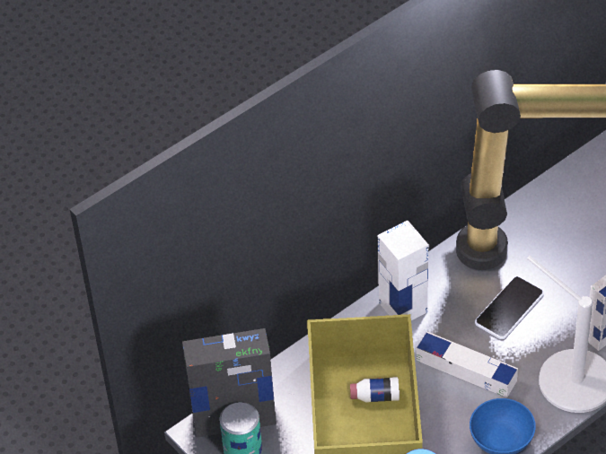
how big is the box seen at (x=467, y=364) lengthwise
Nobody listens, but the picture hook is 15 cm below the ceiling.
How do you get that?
Depth: about 390.3 cm
Endpoints: (419, 345), (514, 383)
Apparent size = sqrt((514 - 419)^2 + (383 - 345)^2) = 102 px
Focal length: about 2010 px
True size = depth * apparent size / focal length = 390.3 * 102 / 2010 = 19.8 cm
